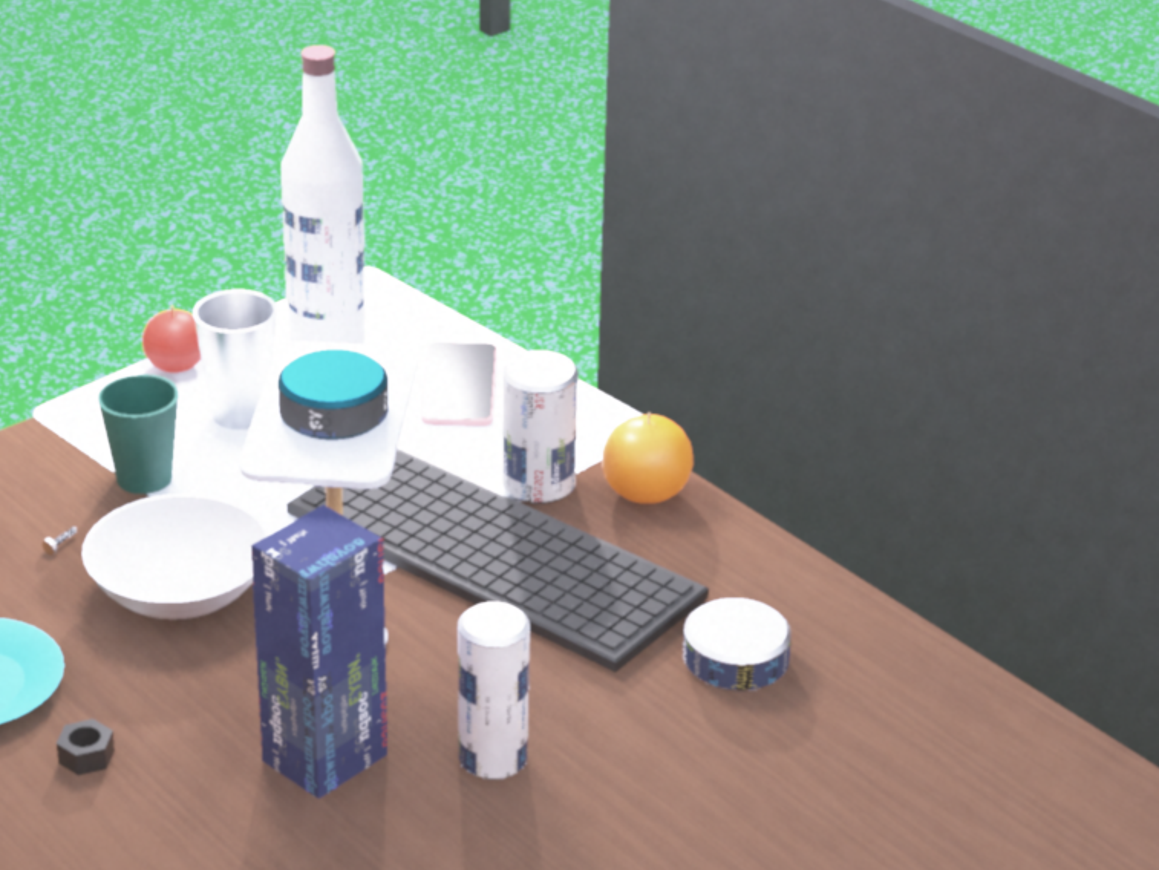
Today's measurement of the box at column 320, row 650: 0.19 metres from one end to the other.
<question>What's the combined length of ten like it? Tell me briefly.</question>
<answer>Going by the figure you gave, it's 1.9 metres.</answer>
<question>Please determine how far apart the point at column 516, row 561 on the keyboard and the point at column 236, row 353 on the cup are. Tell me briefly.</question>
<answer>Straight line: 0.29 metres.</answer>
